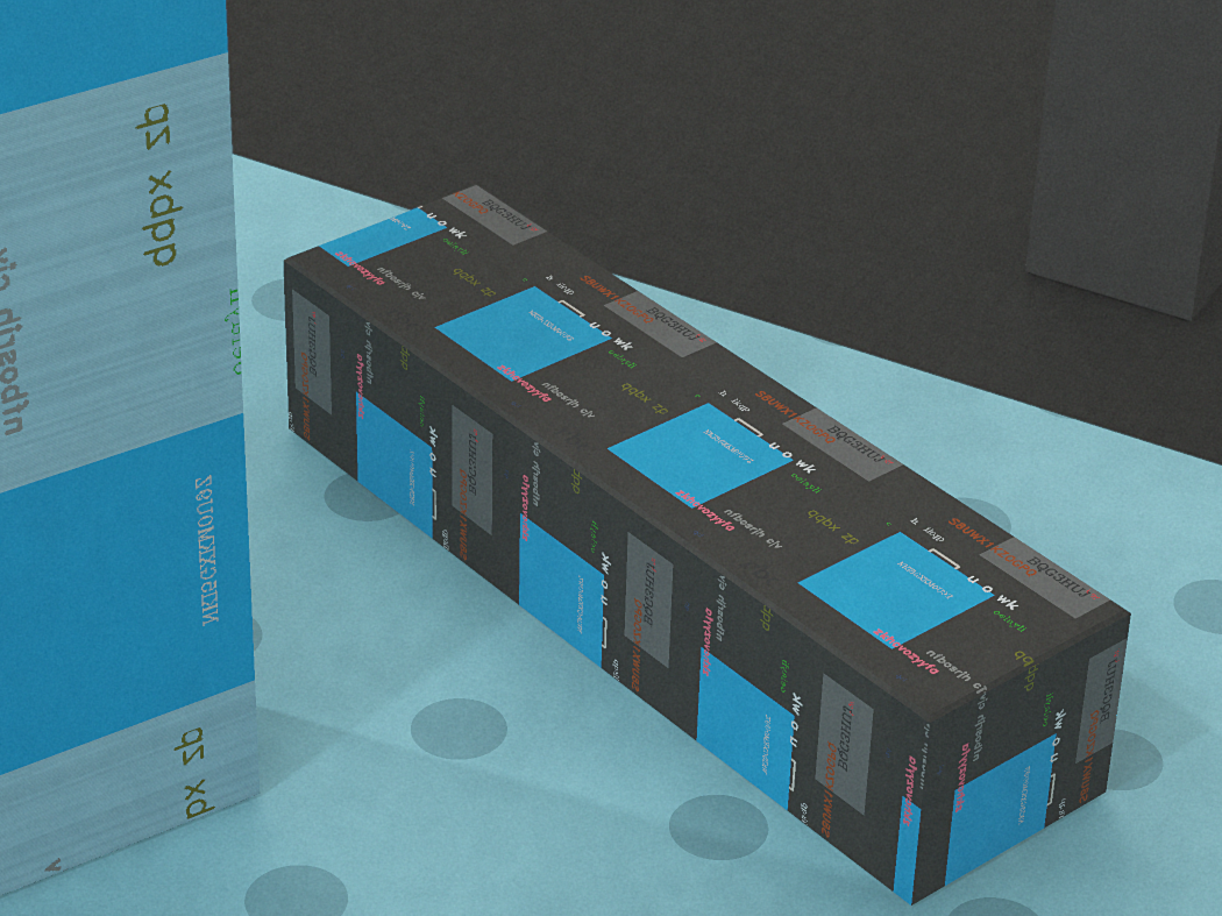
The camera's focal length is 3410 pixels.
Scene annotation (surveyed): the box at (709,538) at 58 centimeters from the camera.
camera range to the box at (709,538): 58 centimeters
